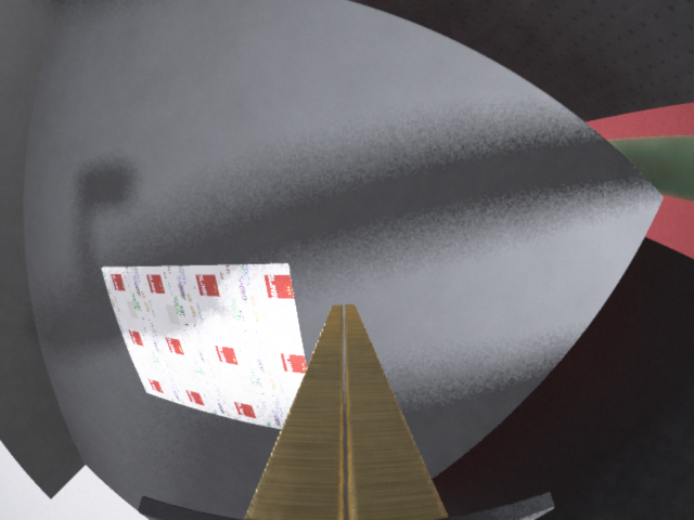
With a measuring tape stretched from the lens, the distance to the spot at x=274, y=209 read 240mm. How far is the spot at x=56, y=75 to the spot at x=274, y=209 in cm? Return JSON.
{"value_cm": 43.7}
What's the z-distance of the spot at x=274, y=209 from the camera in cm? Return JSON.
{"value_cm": 24}
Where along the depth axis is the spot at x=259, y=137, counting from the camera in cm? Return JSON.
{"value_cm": 22.5}
